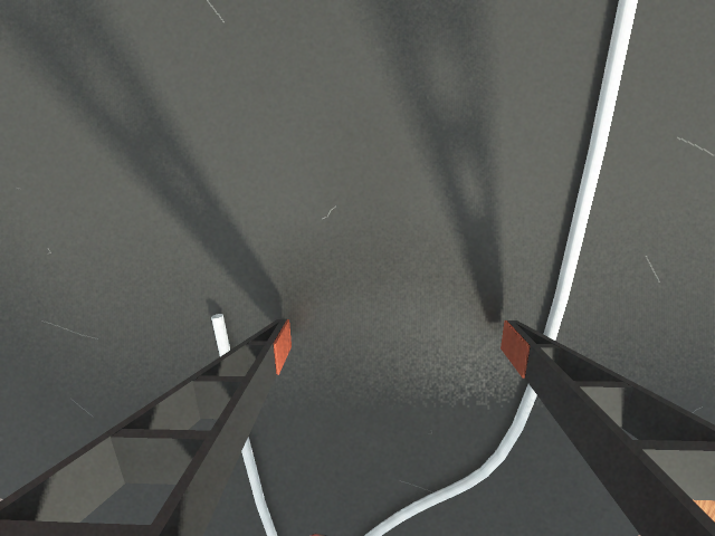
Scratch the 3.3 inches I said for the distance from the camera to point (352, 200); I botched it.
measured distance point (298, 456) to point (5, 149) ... 7.1 inches
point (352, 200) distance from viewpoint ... 4.6 inches
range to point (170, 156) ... 4.5 inches
